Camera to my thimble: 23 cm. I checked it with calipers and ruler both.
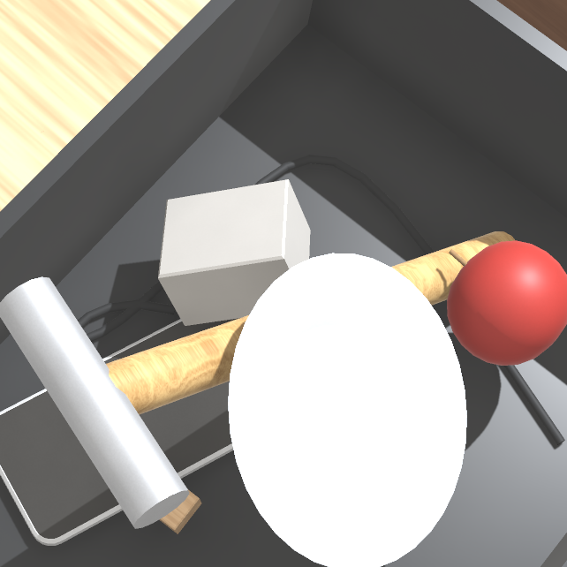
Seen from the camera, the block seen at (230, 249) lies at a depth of 79.5 cm.
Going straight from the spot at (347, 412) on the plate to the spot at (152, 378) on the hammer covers 11 cm.
